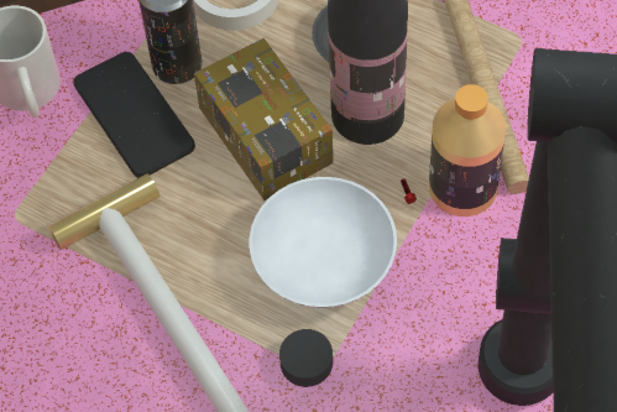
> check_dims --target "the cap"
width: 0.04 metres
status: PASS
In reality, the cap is 0.04 metres wide.
